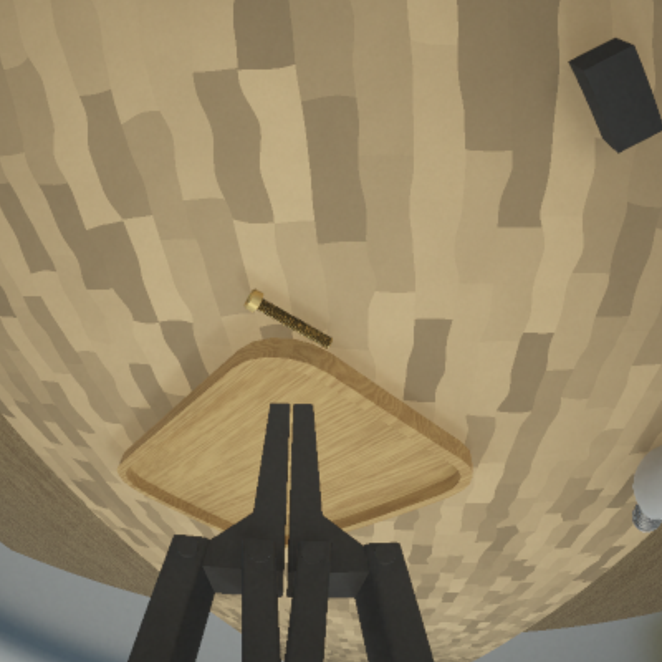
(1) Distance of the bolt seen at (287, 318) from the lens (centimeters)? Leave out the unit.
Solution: 19.6
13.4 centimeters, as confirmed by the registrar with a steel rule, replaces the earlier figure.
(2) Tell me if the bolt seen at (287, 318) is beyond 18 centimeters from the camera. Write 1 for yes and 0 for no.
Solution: 0
